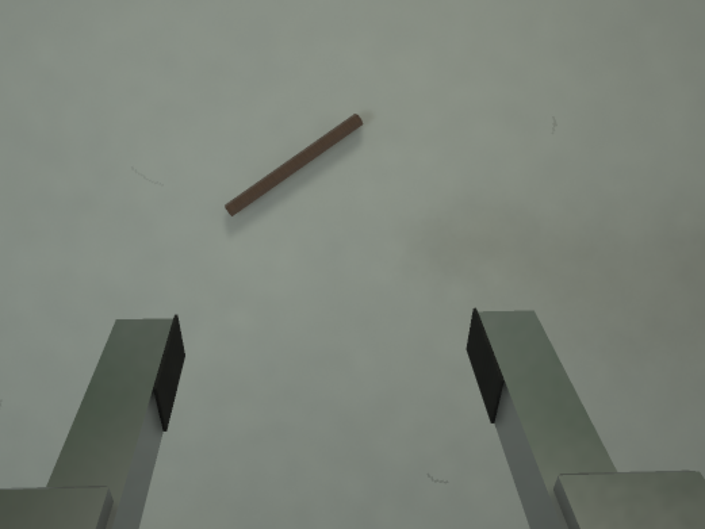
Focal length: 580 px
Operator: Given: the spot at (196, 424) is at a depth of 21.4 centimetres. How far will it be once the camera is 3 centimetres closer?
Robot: 18.4 centimetres.
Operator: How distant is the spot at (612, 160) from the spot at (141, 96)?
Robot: 18 centimetres.
